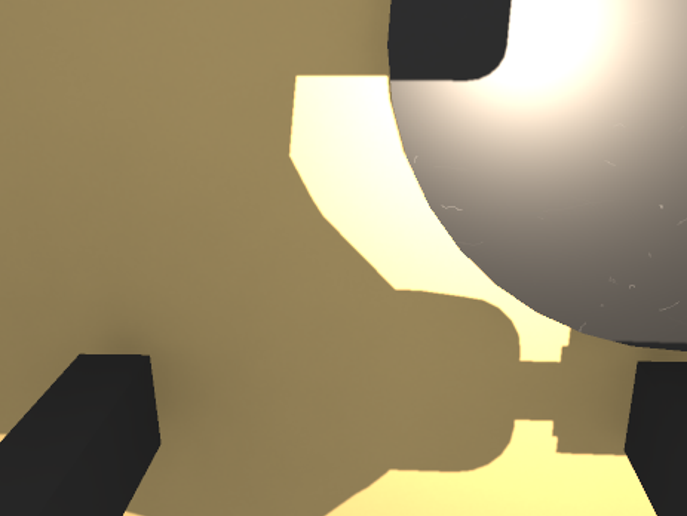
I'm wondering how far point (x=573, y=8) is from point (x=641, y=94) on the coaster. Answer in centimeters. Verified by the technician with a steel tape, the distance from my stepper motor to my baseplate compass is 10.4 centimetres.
1.5 centimetres
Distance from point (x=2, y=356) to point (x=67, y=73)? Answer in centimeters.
5.1 centimetres
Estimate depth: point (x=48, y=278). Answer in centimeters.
10.9 centimetres
